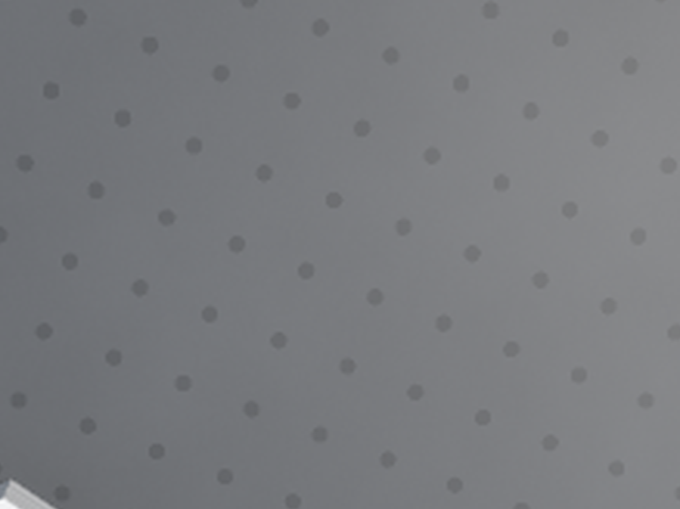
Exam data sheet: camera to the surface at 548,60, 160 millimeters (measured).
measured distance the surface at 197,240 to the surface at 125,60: 25 millimeters
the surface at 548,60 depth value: 160 millimeters
